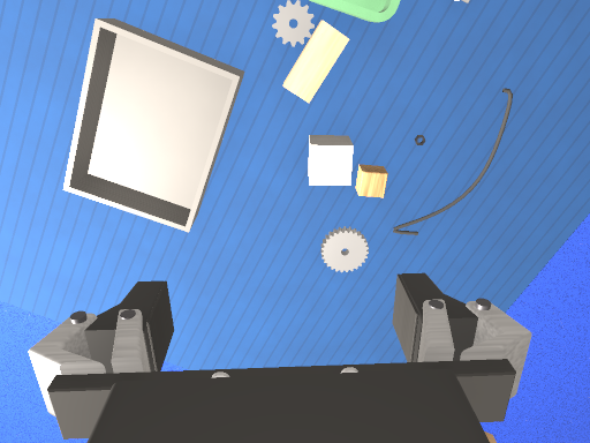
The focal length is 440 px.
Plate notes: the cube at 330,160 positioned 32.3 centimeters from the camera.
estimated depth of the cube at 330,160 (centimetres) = 32.3
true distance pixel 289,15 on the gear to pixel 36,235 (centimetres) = 28.1
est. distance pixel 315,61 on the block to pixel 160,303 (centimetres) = 24
